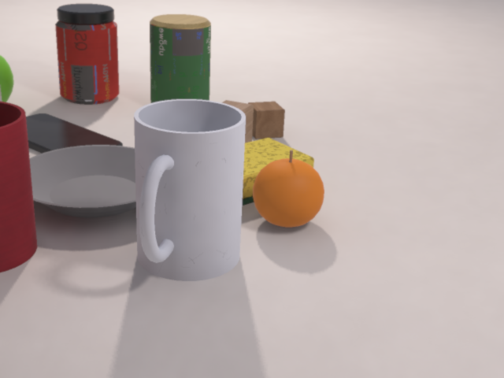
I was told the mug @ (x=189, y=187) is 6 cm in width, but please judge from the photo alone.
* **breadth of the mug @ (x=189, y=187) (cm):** 8
